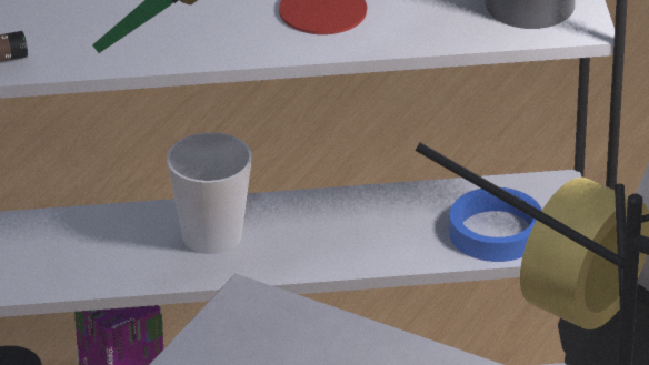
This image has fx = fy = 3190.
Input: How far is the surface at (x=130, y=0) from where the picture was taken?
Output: 10.3 feet
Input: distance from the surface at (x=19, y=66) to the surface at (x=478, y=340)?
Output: 3.6 feet
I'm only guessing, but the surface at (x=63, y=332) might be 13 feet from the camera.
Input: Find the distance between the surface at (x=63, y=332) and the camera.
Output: 13.2 feet
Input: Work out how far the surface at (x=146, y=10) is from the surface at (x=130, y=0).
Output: 1.9 feet
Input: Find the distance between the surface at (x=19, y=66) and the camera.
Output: 10 feet
